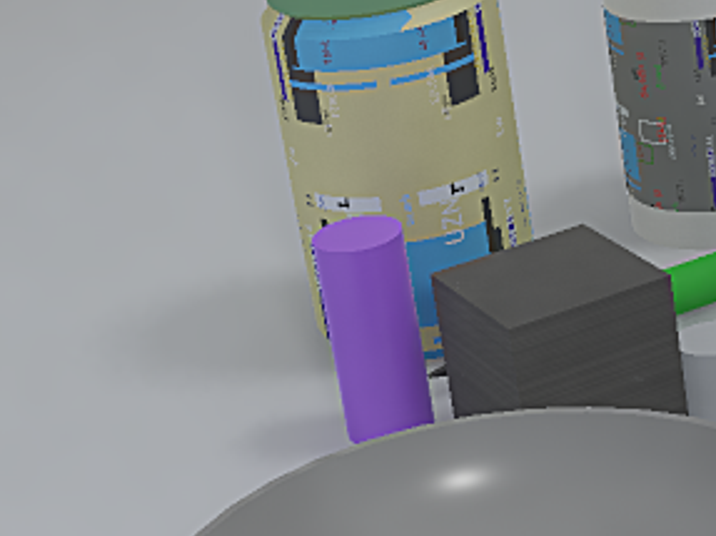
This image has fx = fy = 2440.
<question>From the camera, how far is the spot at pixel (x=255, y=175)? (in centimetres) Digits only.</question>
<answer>104.1</answer>
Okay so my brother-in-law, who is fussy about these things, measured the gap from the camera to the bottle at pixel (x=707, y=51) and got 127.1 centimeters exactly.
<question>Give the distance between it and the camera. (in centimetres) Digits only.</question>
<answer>127.1</answer>
